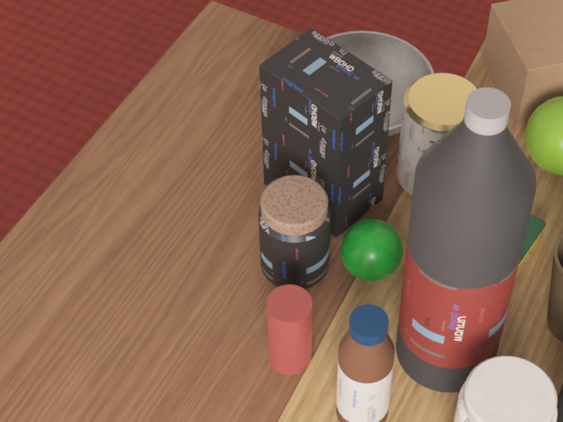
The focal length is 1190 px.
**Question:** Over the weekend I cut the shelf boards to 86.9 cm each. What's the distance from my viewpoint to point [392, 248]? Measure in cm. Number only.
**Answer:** 105.7

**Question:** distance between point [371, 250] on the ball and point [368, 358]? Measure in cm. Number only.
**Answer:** 16.1

